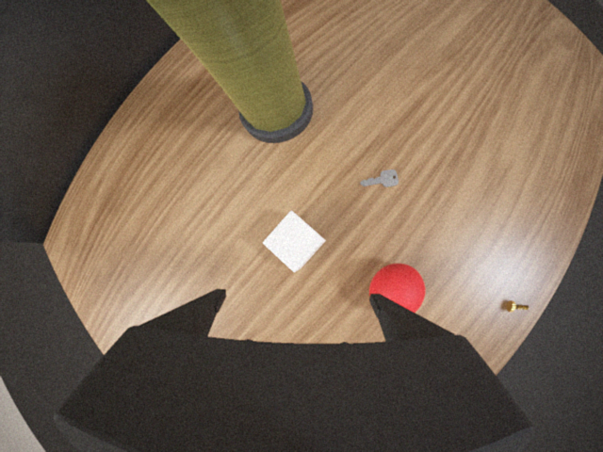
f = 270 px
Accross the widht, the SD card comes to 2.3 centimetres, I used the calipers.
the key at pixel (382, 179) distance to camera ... 28.4 centimetres
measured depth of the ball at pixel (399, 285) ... 22.4 centimetres
